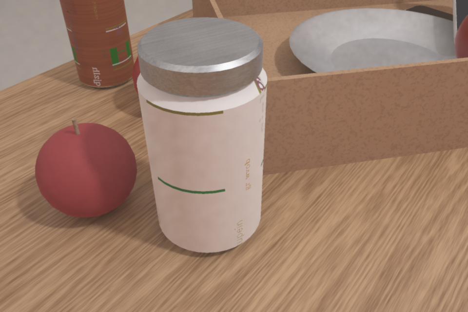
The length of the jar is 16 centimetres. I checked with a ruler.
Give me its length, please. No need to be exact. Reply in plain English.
That's given as 16 centimetres.
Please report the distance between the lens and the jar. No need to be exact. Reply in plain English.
That's 25 centimetres.
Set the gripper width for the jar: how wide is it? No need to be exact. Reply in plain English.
8 centimetres
